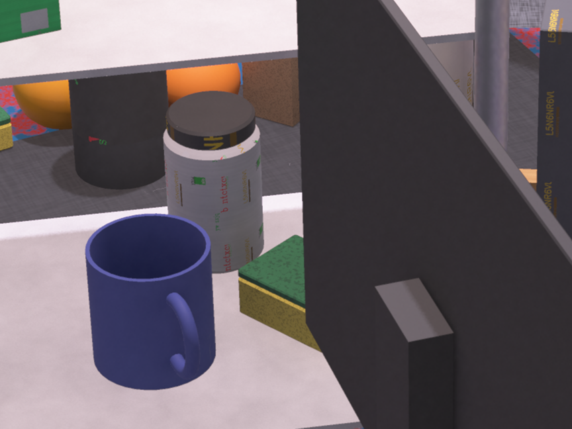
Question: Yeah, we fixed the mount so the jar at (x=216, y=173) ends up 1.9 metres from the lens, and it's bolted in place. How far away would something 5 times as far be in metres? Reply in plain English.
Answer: It works out to 9.5 metres.

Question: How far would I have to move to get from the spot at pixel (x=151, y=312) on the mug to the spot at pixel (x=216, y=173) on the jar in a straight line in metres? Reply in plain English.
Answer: 0.15 metres

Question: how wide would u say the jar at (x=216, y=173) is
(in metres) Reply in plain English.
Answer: 0.07 metres wide.

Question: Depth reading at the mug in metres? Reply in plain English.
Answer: 1.8 metres.

